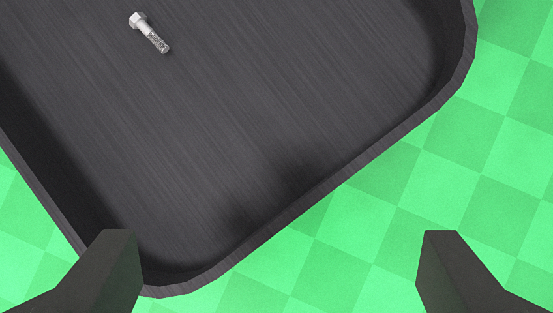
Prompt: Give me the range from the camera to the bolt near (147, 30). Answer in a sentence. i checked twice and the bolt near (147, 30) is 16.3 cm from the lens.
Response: That's given as 16.3 cm.

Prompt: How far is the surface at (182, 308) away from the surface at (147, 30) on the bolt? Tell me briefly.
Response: 11.1 cm

